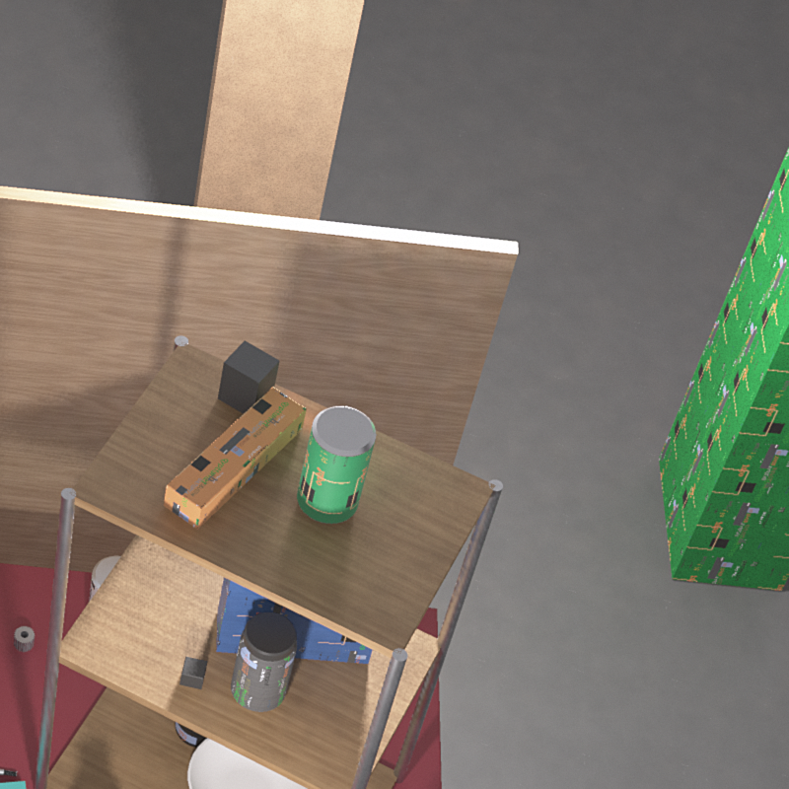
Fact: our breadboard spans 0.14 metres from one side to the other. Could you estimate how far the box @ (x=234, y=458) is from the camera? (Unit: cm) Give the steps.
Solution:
Actual size ≈ 5.4 cm
Edge pixels: (217, 438), (252, 475)
Apparent size = √((252 − 217)² + (475 − 438)²) = 51 px
Focal length ≈ 2200 px
Distance from the camera = focal length × actual size / apparent size = 2200 × 5.4 / 51 = 232.9 cm
